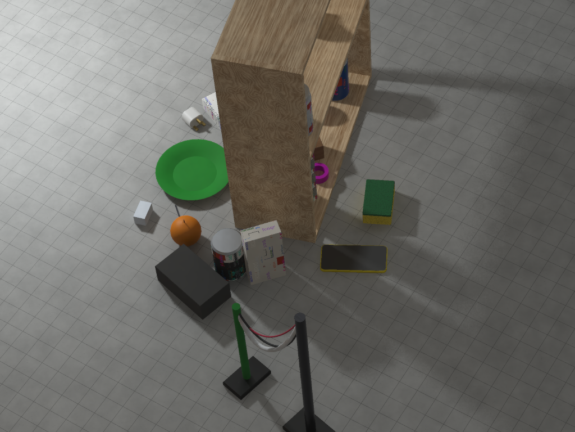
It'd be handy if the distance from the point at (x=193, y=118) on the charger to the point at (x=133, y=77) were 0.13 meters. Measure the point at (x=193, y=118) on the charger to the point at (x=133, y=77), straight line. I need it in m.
0.24 meters

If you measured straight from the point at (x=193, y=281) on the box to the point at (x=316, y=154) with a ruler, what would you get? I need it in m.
0.46 meters

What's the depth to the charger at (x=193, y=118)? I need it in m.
3.99 meters

